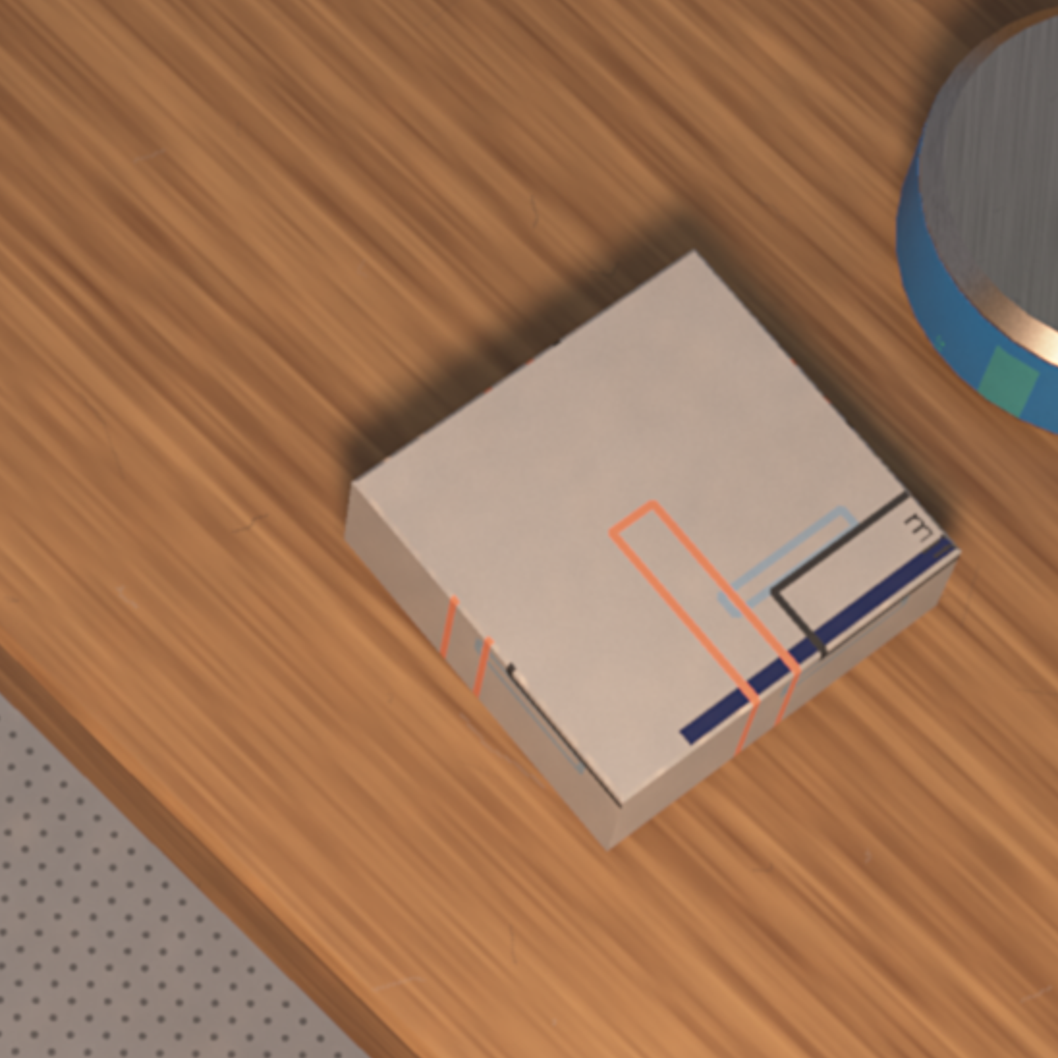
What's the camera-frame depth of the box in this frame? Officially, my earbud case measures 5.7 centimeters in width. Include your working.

True size ≈ 8.6 cm
Edges: (464, 678), (830, 404)
Size in the image = sqrt((830 - 464)^2 + (678 - 404)^2) = 457 px
Focal length ≈ 4170 px
Distance = focal length * true size / size in the image = 4170 * 8.6 / 457 = 78.5 cm
